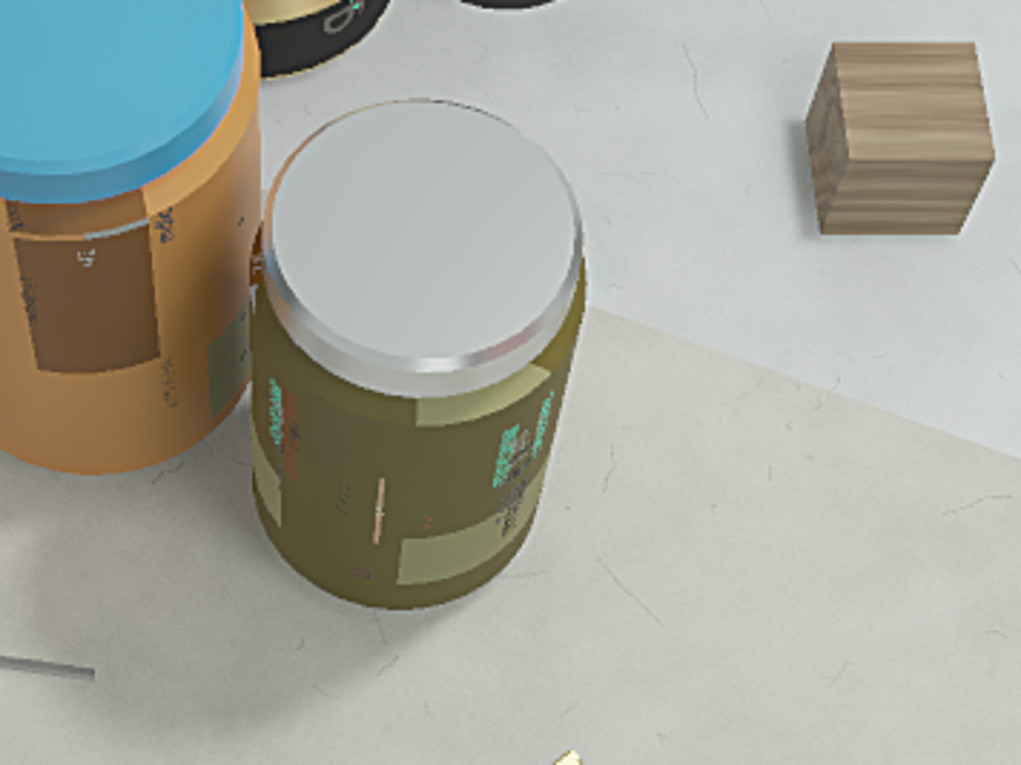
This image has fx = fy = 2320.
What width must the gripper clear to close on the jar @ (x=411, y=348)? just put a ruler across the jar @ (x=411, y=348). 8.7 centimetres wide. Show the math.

Physical span = 8.7 cm, as given
No estimate is needed, so the answer is 8.7 cm.
